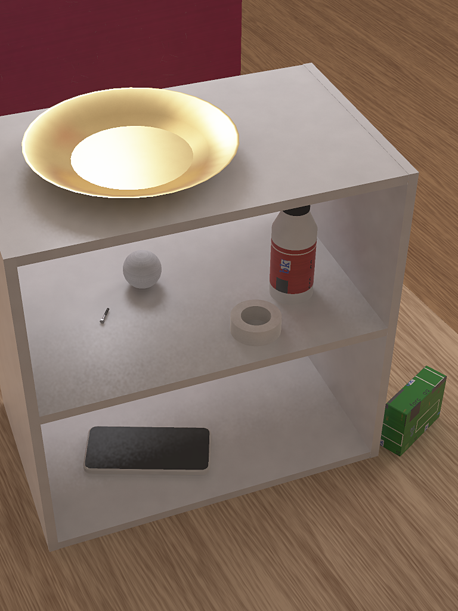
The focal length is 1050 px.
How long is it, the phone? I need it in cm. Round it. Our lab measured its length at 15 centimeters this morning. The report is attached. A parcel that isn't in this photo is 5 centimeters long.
15 centimeters

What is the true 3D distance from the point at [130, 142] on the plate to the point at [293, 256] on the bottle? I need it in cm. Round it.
around 22 centimeters

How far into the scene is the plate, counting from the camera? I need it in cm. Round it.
around 106 centimeters

